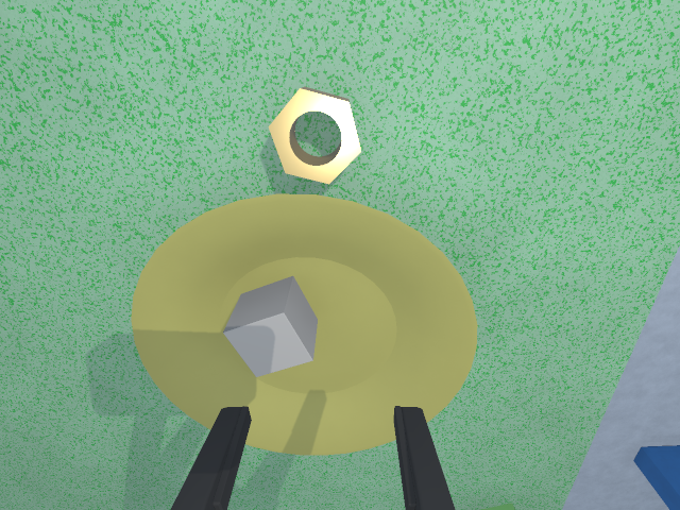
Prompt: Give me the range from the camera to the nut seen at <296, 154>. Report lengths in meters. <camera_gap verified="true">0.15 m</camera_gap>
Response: 0.15 m

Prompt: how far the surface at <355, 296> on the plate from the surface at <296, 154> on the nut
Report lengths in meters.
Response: 0.091 m

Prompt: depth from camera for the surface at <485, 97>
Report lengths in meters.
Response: 0.152 m

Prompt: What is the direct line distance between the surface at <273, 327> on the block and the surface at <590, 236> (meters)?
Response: 0.178 m

